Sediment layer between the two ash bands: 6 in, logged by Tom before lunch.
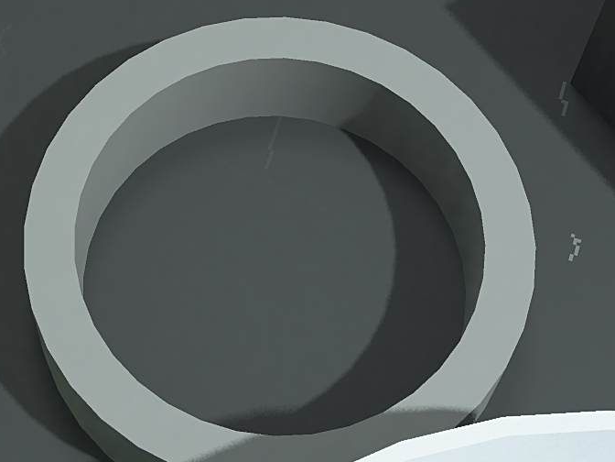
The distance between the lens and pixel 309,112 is 13 in.
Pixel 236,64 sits 12 in from the camera.
